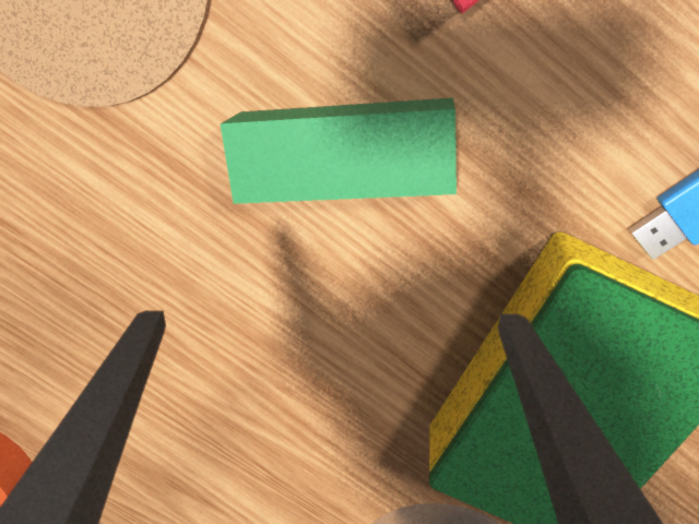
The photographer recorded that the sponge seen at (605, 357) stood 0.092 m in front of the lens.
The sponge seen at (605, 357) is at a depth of 0.092 m.
